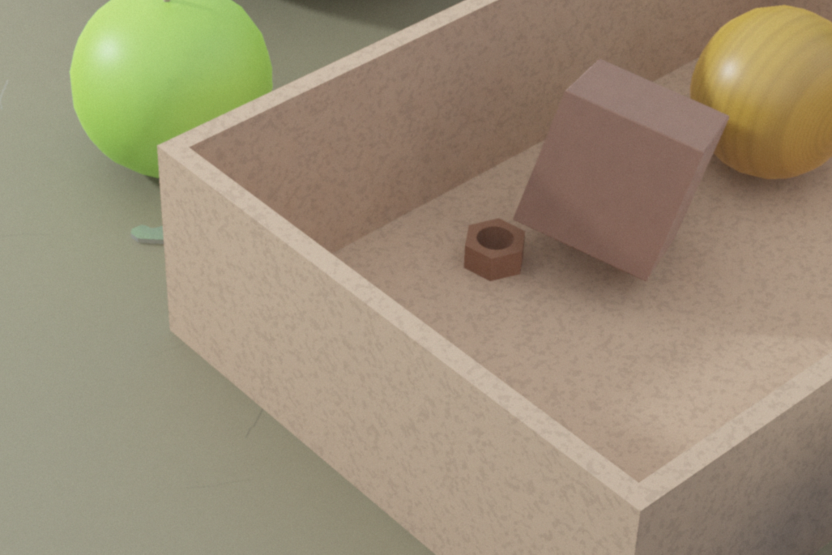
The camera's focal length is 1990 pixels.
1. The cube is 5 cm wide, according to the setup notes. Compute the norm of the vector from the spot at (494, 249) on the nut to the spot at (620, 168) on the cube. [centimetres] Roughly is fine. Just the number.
5
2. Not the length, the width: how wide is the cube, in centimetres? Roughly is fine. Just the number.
5
